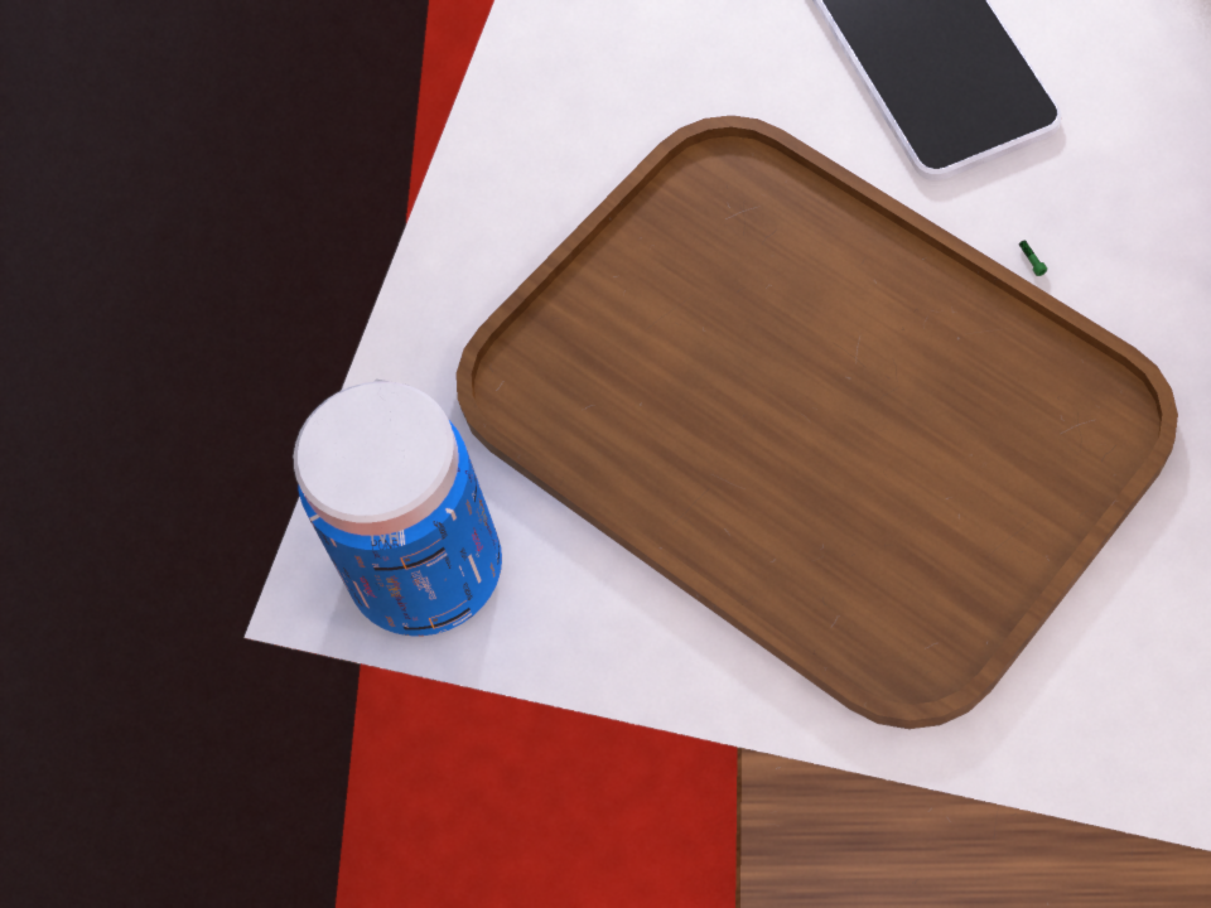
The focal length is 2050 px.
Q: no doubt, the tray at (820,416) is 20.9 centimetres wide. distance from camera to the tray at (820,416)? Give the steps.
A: Physical size ≈ 20.9 cm (given)
Opposite edges: (575, 229), (1072, 586)
Size in pixels = √((1072 - 575)² + (586 - 229)²) = 612 px
Distance = focal length × physical size / size in pixels = 2050 × 20.9 / 612 = 70.0 cm
